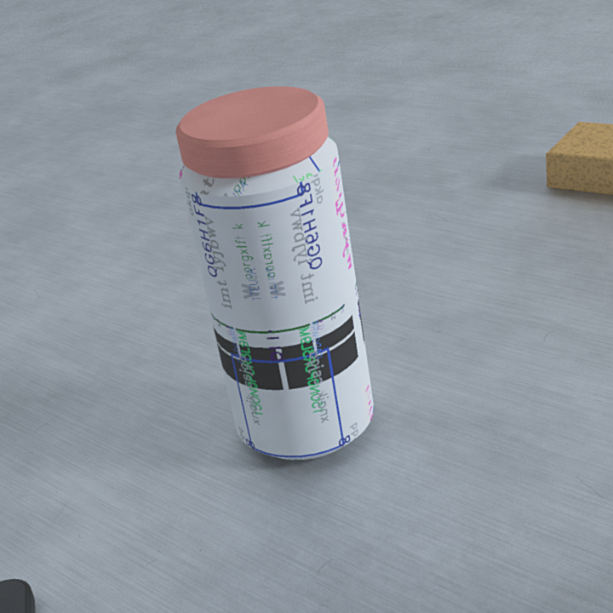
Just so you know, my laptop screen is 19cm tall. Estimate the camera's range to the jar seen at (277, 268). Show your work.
Real span ≈ 15.3 cm
Edges: (242, 90), (323, 456)
Apparent span = √((323 − 242)² + (456 − 90)²) = 375 px
Focal length ≈ 1020 px
Distance from the camera = focal length × real span / apparent span = 1020 × 15.3 / 375 = 41.6 cm
